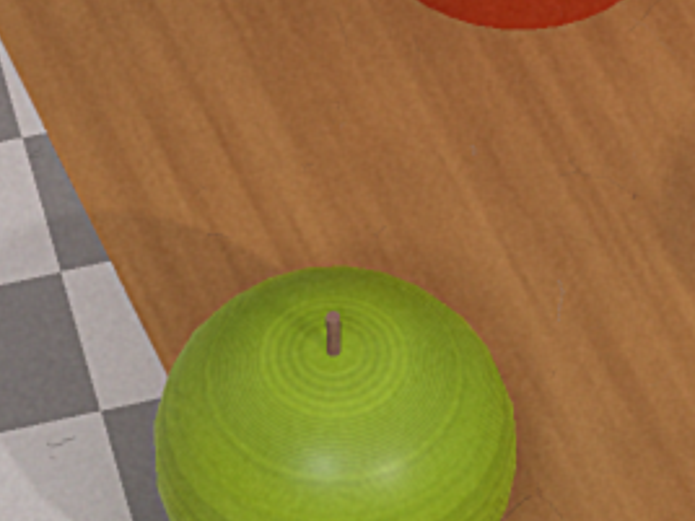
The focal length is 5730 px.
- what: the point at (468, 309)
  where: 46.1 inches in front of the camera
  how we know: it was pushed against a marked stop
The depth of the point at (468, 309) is 46.1 inches.
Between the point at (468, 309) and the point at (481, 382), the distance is 3 inches.
